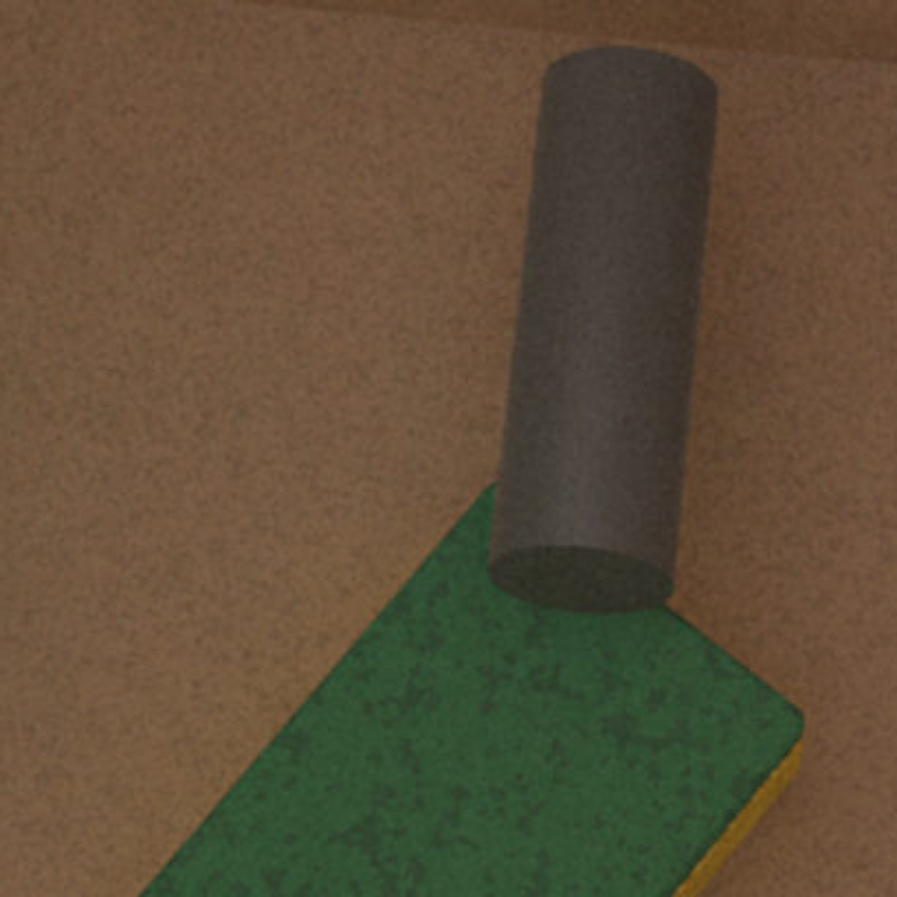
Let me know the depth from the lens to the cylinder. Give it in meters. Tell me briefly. Maybe 0.569 m.
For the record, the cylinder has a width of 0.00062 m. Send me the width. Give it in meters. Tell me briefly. That 0.00062 m doesn't fit this picture. I'd estimate 0.027 m.
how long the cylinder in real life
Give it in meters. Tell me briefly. 0.086 m.
